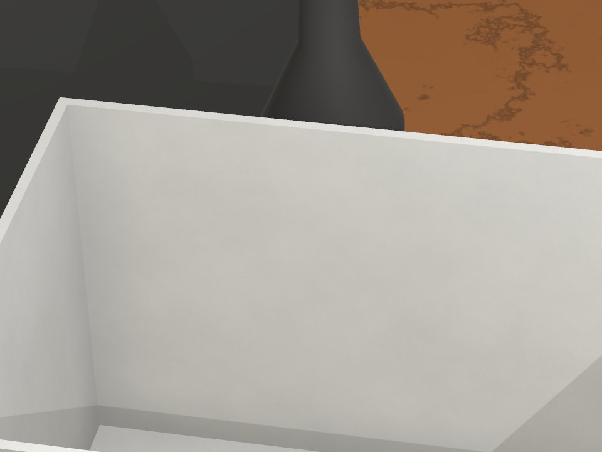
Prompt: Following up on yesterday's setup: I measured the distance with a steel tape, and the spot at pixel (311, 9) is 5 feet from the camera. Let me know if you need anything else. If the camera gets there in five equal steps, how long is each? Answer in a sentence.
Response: That would be 1 foot.

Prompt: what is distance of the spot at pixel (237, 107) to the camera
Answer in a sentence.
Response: It's 7 feet away.

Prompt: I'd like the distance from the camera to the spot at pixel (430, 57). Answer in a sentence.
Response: That's 11.8 feet.

